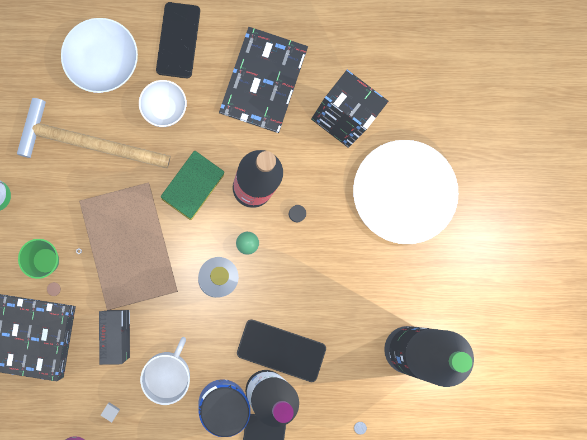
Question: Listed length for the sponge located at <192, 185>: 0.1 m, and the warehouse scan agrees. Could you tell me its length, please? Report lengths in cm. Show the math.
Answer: Actual size = 10.0 cm (from the question)
There's nothing to calculate: the length is 10.0 cm.
